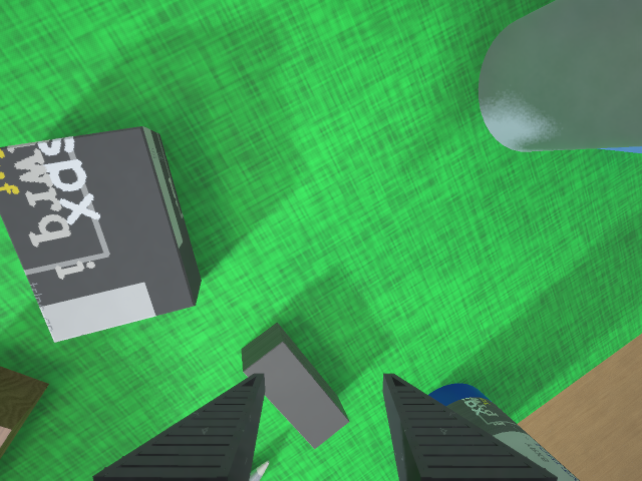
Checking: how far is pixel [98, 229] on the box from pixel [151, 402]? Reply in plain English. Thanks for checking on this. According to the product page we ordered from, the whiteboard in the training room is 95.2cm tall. It comes to 10.5cm.
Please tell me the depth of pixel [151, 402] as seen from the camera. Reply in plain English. Around 18cm.
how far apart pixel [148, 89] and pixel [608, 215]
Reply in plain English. Straight line: 29.3cm.
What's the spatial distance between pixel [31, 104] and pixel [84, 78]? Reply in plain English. Somewhere around 2.4cm.
